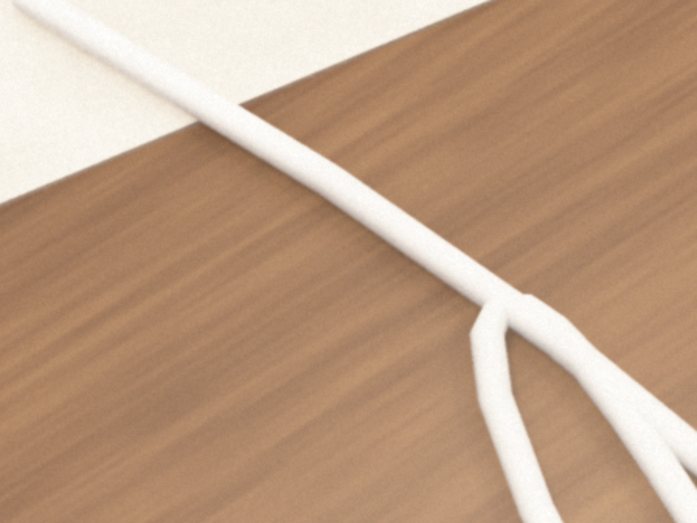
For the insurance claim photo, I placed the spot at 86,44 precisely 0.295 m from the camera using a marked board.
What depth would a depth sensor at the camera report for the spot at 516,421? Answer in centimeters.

26.8

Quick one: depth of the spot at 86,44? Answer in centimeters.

29.5

